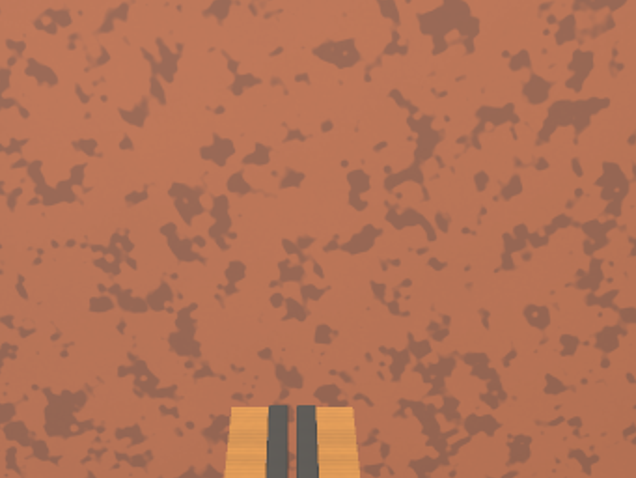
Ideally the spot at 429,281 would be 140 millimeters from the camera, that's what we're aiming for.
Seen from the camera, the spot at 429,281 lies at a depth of 175 millimeters.
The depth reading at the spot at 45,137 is 164 millimeters.
